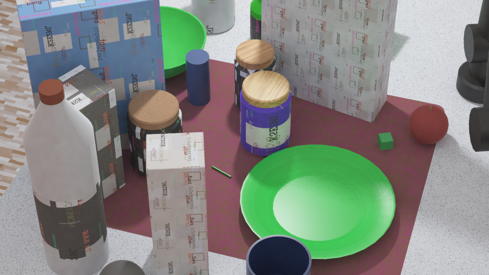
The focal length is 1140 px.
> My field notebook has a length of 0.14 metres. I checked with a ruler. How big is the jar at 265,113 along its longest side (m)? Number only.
0.13
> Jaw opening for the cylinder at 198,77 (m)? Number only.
0.04
